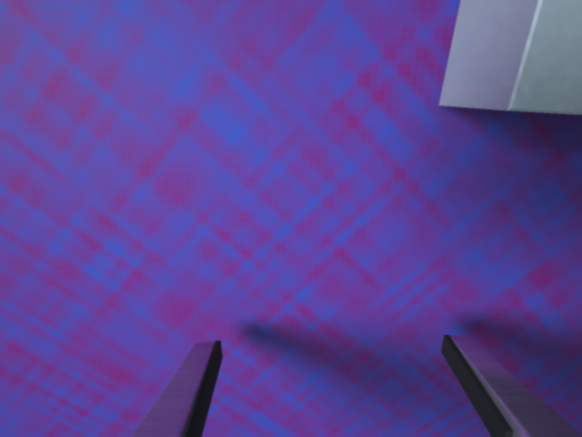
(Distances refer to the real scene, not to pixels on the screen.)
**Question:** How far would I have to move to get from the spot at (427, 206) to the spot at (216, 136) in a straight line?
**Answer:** The distance is about 2.5 inches.

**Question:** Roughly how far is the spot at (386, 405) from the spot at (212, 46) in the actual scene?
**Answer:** Estimated: 5.4 inches.

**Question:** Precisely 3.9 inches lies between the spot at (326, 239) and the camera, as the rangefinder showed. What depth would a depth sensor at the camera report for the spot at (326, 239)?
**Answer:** 3.9 inches, as you mentioned.

